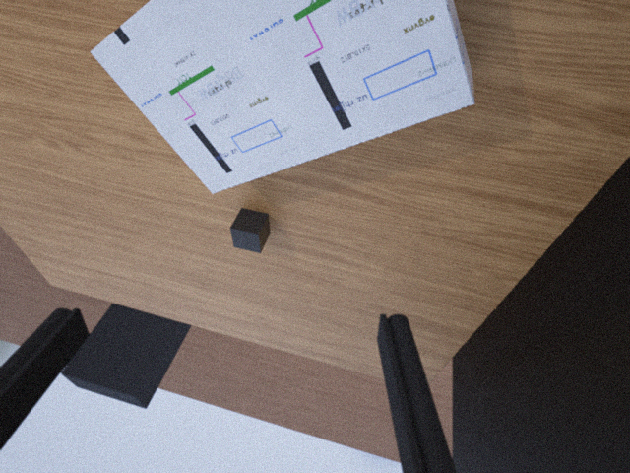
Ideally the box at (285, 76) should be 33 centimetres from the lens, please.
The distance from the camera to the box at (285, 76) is 23.1 centimetres.
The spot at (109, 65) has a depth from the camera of 25.9 centimetres.
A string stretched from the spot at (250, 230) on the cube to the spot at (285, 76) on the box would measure 18.4 centimetres.
